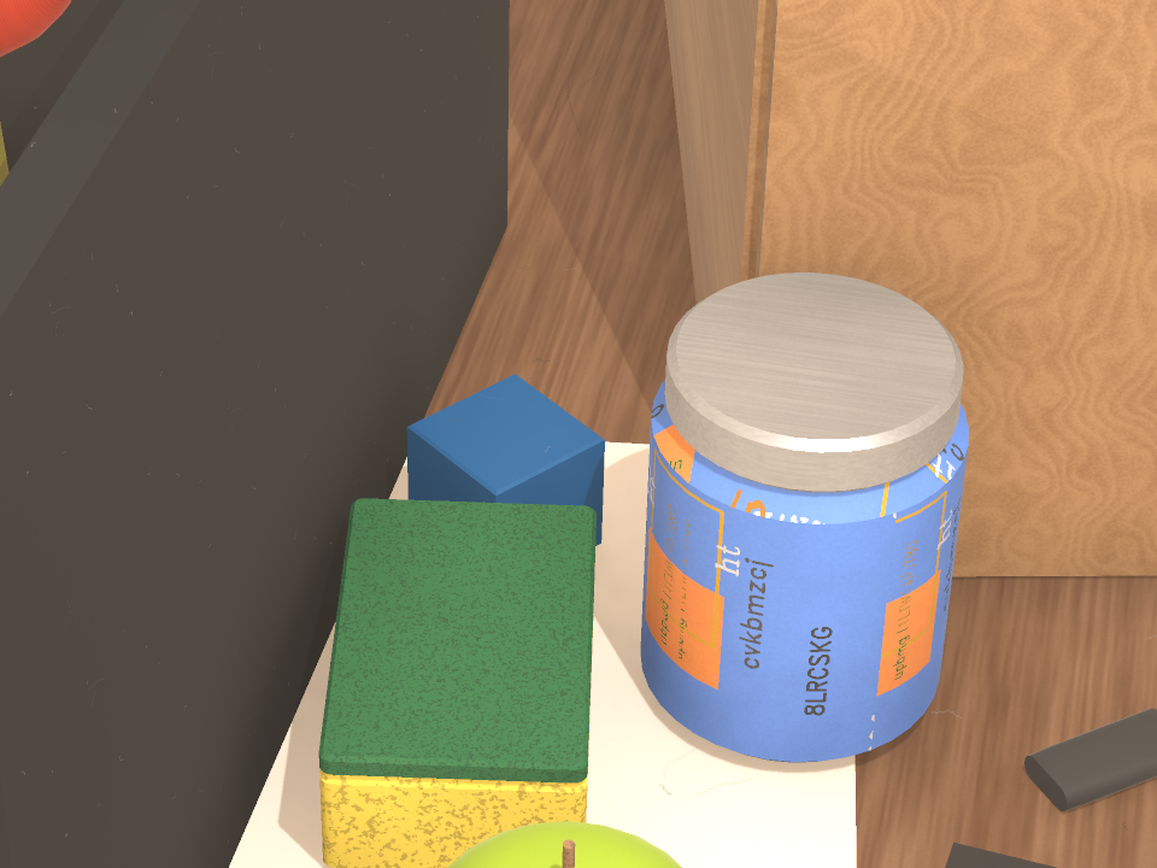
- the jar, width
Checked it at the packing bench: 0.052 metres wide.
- 0.052 metres wide.
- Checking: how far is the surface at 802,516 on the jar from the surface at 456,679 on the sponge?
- Straight line: 0.064 metres.
